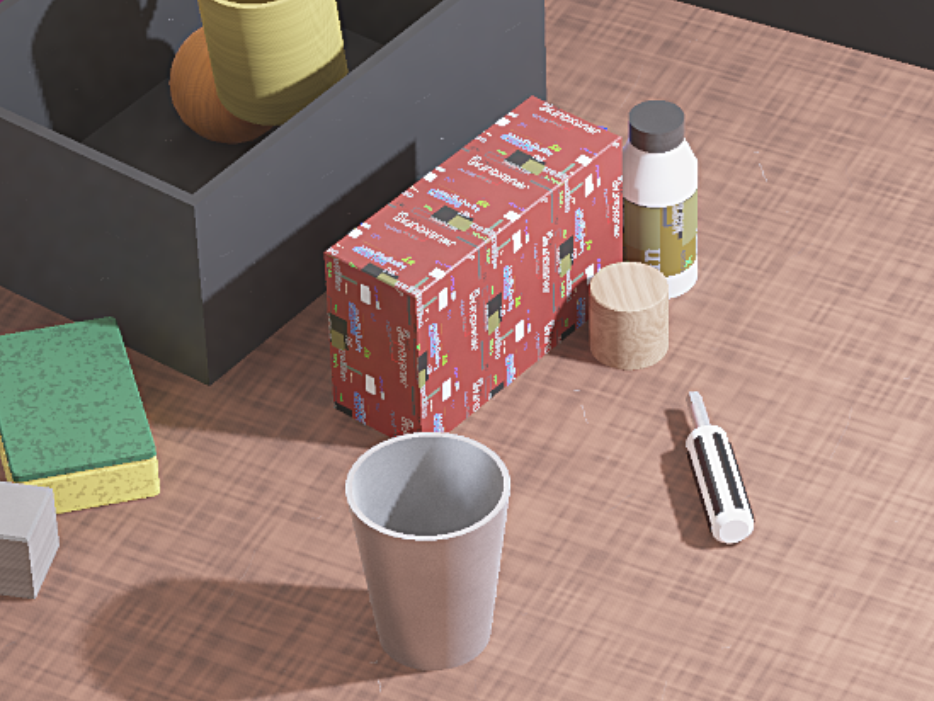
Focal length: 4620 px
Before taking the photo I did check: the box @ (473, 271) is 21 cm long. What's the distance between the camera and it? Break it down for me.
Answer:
Actual span = 21.0 cm (given)
Opposite edges: (332, 386), (622, 154)
Apparent span = sqrt((622 - 332)^2 + (386 - 154)^2) = 371 px
Depth = focal length * actual span / apparent span = 4620 * 21.0 / 371 = 261.5 cm
